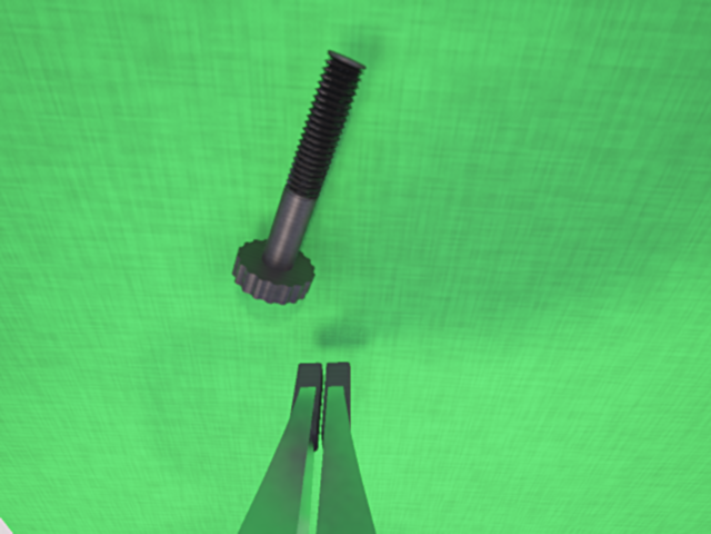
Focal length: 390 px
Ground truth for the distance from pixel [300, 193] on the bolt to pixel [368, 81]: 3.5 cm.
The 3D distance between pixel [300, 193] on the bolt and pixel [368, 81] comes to 3.5 cm.
